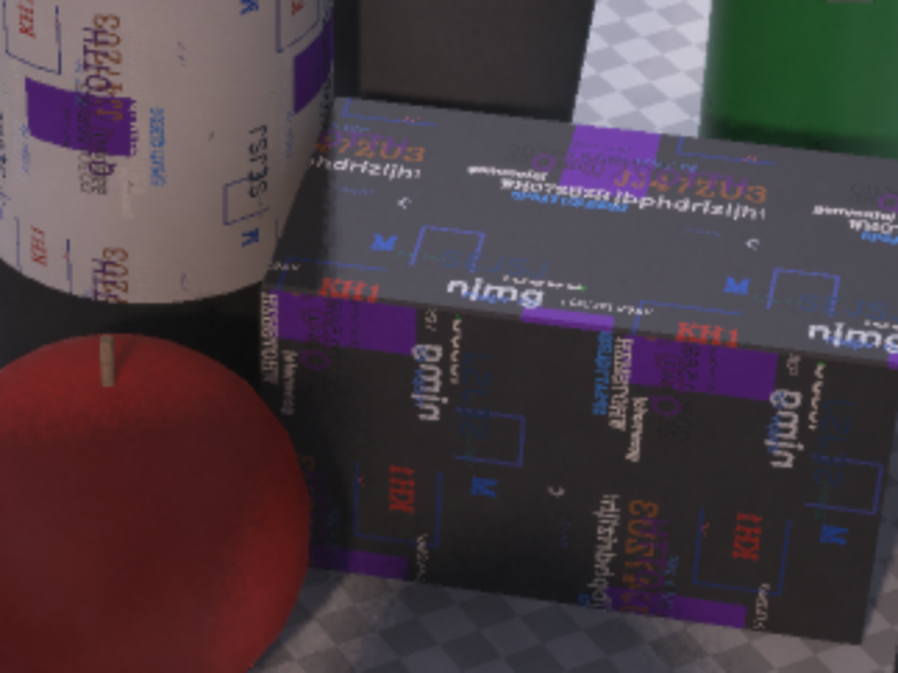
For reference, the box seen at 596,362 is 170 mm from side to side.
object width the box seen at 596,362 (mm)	170
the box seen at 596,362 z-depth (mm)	907
